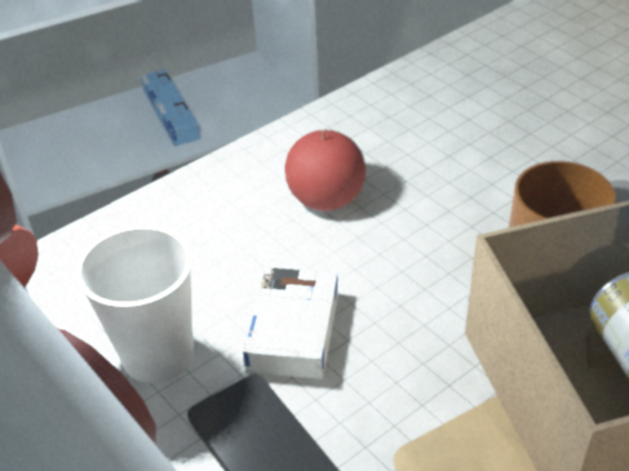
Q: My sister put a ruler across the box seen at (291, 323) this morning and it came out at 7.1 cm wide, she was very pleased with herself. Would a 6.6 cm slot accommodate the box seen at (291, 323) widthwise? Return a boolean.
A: False
